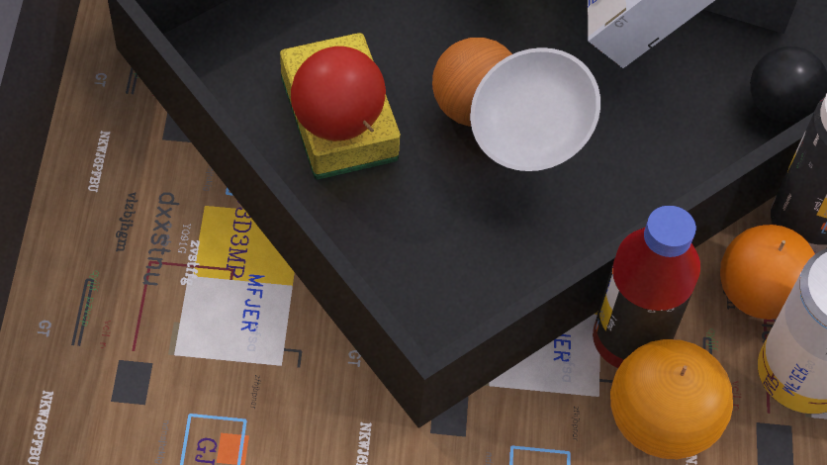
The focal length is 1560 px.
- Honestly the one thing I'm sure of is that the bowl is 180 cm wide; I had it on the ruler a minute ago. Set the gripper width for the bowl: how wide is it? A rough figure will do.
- I think there's been a mix-up: it looks like 9 cm, not 180 cm.
